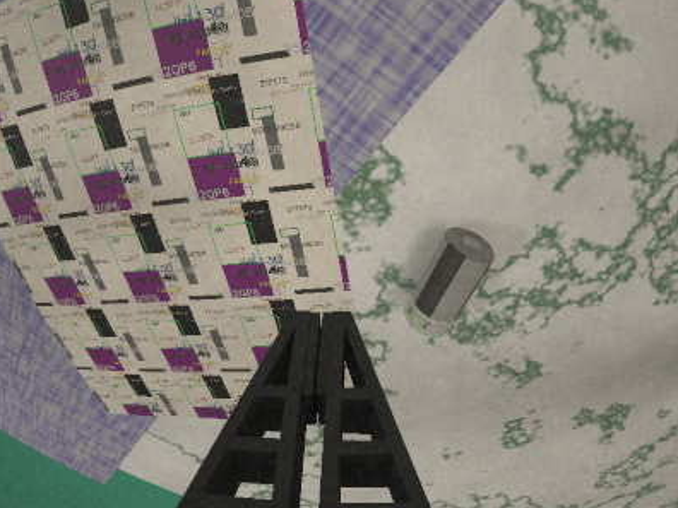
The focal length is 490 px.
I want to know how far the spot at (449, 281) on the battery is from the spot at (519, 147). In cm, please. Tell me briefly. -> About 6.8 centimeters, straight-line.
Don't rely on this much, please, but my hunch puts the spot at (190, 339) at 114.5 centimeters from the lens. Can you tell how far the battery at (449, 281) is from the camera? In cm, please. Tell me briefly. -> Depth: 22.1 centimeters.
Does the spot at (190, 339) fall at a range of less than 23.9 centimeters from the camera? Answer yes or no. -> No.
